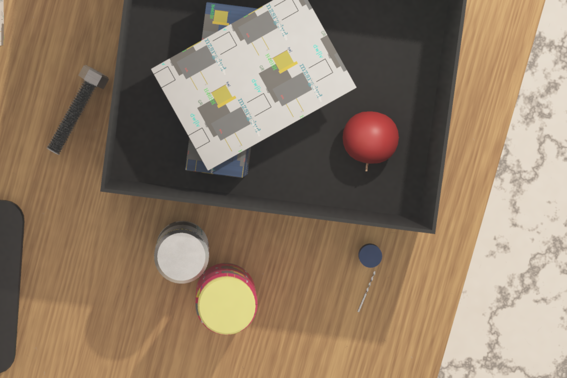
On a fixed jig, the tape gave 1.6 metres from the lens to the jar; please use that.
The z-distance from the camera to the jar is 1.6 metres.
